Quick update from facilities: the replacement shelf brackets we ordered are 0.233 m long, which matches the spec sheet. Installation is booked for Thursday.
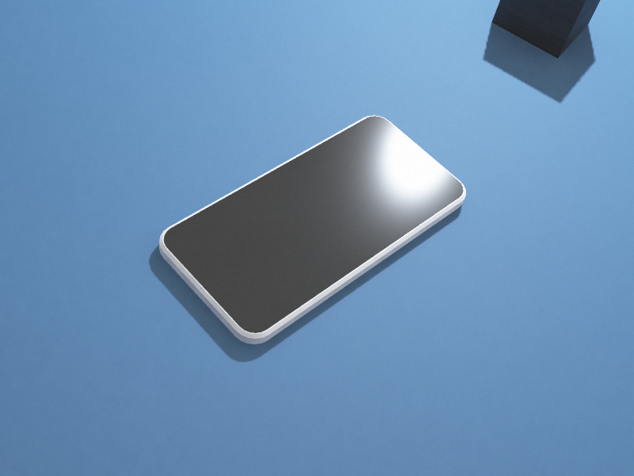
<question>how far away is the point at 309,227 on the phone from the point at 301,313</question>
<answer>0.049 m</answer>
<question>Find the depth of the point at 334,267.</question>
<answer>0.406 m</answer>
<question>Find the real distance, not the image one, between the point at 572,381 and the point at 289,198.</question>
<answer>0.164 m</answer>
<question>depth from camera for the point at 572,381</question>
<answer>0.397 m</answer>
